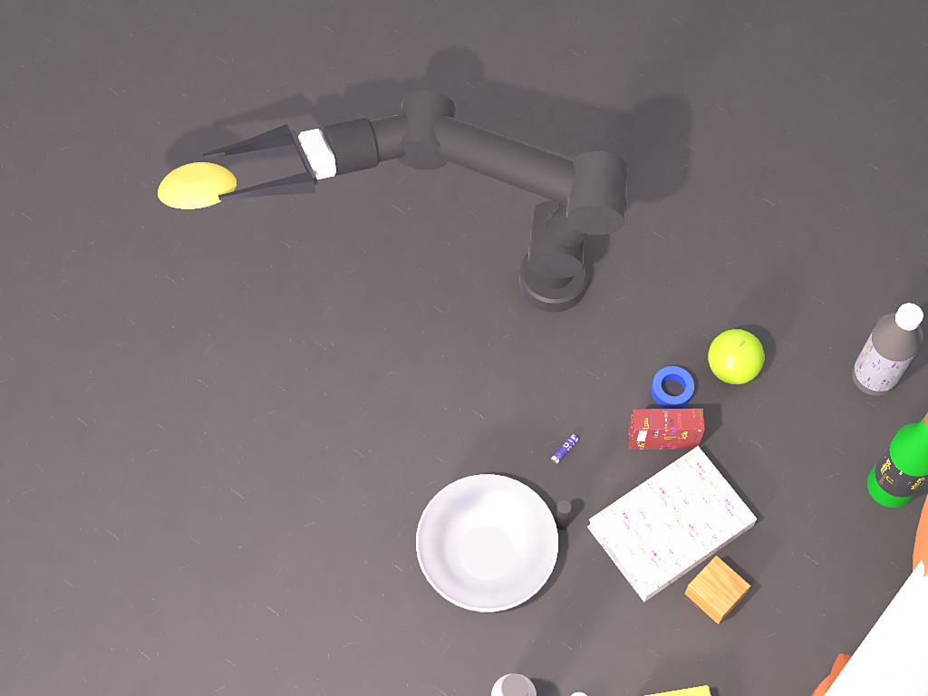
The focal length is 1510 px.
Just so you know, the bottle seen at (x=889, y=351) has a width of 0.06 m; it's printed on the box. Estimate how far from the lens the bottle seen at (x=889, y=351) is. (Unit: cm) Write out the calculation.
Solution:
Real span ≈ 6.0 cm (given)
Edge pixels: (869, 336), (911, 360)
Apparent span = √((911 − 869)² + (360 − 336)²) = 48 px
Depth = focal length × real span ÷ apparent span = 1510 × 6.0 ÷ 48 = 188.8 cm
